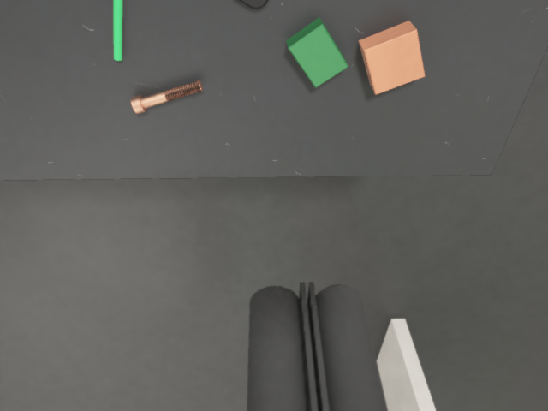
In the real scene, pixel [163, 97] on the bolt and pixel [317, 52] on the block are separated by 0.139 meters, point to point.
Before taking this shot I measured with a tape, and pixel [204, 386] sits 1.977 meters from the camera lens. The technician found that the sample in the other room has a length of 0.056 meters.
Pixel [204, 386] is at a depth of 1.977 meters.
